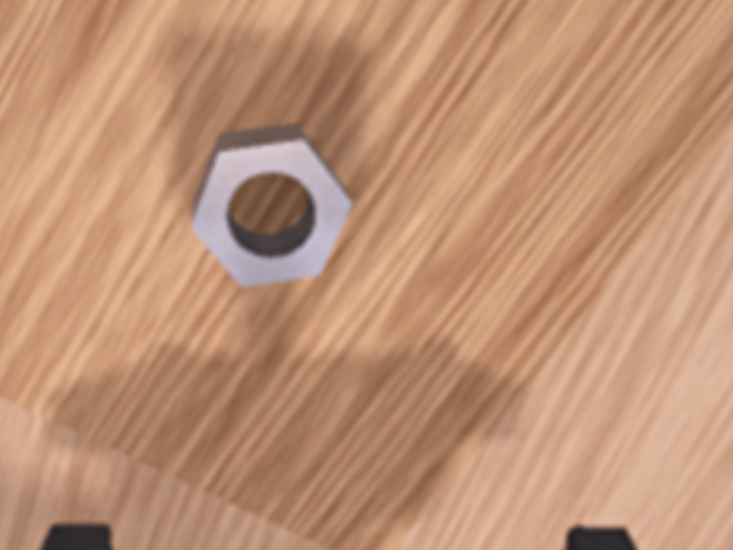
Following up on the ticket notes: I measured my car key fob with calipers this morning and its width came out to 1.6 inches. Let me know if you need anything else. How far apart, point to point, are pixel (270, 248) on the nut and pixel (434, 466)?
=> ~4 inches
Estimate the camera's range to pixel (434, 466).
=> ~12.8 inches
